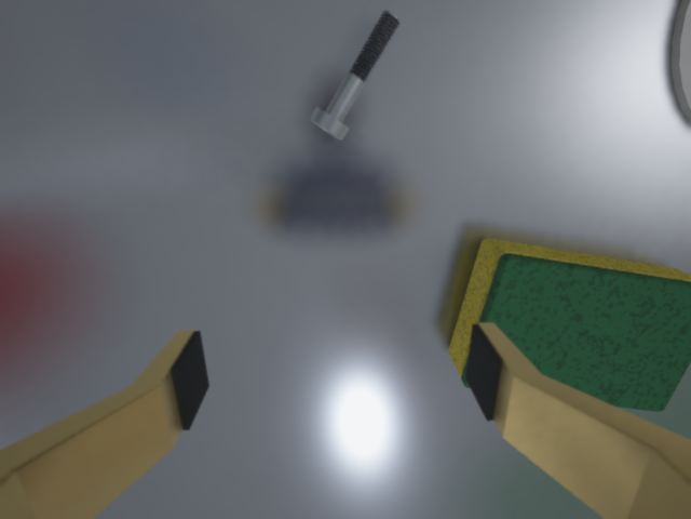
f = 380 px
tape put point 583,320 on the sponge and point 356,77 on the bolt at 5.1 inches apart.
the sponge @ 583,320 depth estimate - 6.1 inches
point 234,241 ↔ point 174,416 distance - 3.7 inches
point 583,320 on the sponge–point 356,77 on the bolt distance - 5.1 inches
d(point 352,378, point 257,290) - 2.6 inches
